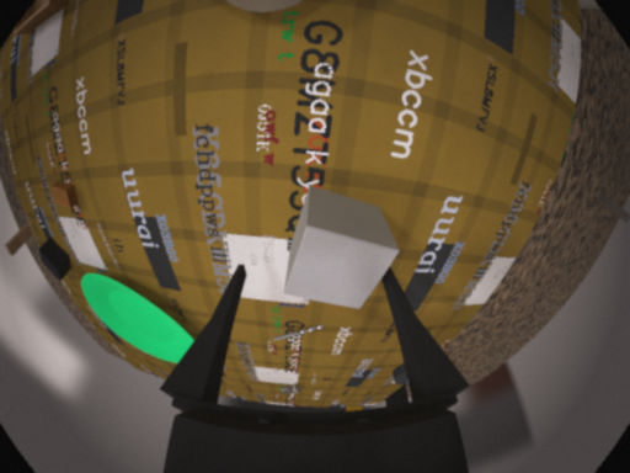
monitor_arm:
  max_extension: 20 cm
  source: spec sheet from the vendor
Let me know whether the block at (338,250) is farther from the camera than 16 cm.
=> no
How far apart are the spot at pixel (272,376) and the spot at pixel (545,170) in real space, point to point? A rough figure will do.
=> 48 cm
